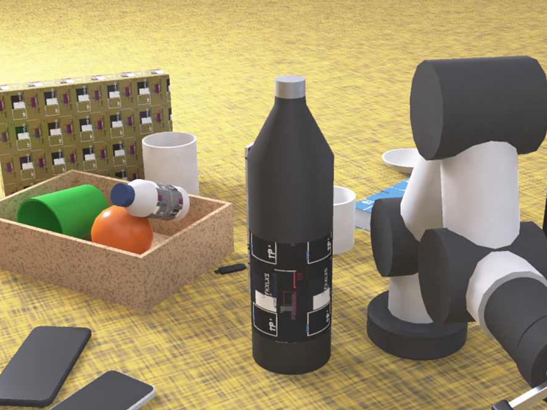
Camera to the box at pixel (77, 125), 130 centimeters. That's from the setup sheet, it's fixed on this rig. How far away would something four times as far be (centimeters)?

520

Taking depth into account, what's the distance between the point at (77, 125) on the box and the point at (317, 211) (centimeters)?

64.9

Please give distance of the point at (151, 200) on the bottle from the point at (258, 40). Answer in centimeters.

176

